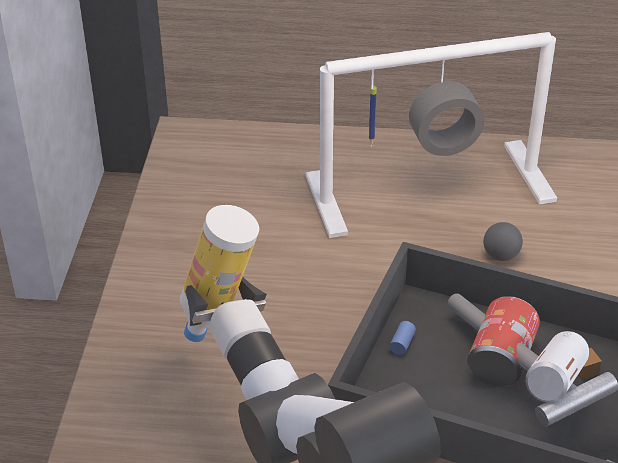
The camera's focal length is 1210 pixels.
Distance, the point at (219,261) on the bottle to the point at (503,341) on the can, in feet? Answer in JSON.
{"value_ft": 1.3}
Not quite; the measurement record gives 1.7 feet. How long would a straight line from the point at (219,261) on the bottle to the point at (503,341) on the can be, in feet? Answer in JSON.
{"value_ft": 1.7}
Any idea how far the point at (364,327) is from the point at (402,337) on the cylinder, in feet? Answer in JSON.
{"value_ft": 0.3}
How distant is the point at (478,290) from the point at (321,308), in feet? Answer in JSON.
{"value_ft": 1}
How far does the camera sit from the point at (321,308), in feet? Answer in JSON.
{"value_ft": 7.6}
